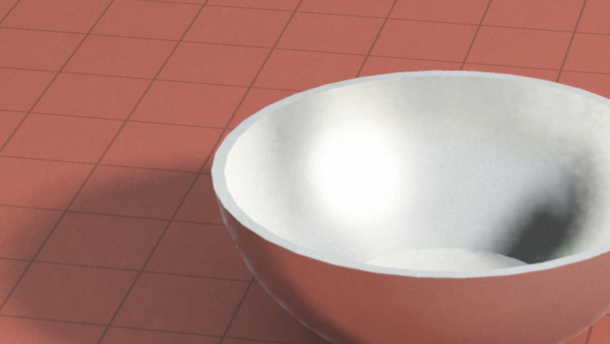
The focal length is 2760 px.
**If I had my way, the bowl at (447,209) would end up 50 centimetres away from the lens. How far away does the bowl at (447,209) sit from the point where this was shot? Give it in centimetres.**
about 67.7 centimetres

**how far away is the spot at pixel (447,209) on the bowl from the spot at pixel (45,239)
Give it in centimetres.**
about 10.1 centimetres

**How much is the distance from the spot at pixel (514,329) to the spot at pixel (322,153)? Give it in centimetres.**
about 9.4 centimetres

